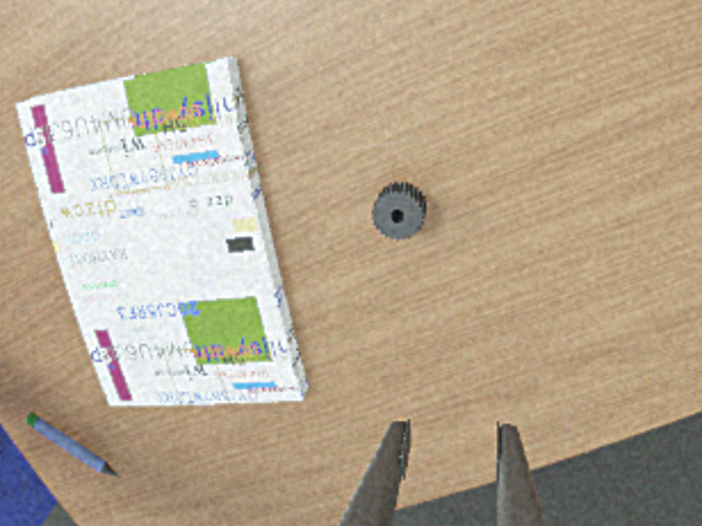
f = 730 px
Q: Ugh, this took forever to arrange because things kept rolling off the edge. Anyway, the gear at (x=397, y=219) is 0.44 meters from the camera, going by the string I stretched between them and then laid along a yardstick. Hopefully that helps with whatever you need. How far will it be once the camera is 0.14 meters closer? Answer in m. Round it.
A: 0.3 meters
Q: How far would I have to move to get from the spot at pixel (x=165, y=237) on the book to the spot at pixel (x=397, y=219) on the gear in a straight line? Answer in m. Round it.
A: 0.16 meters
